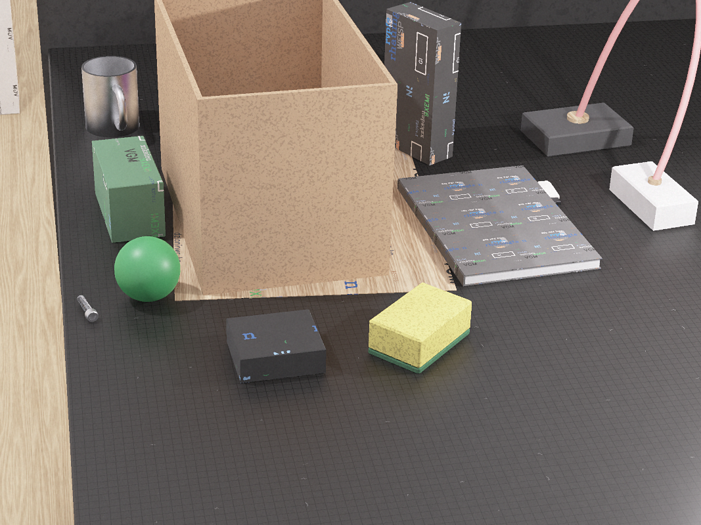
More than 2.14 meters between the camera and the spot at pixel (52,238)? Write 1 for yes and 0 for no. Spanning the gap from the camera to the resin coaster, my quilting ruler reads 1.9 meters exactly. 1.
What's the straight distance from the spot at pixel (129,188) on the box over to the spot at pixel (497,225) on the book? Around 0.41 meters.
